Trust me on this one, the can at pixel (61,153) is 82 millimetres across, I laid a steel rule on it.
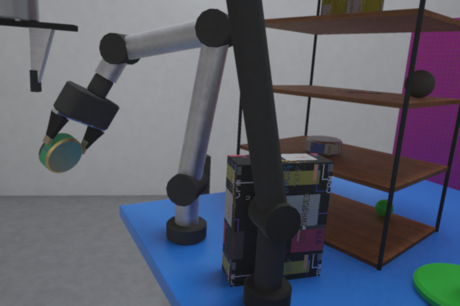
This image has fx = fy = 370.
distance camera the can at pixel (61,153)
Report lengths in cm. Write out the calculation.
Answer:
Actual size = 8.2 cm (your figure)
Edge pixels: (46, 167), (74, 138)
Apparent size = sqrt((74 - 46)^2 + (167 - 138)^2) = 40 px
Distance from the camera = focal length * actual size / apparent size = 370 * 8.2 / 40 = 75.8 cm
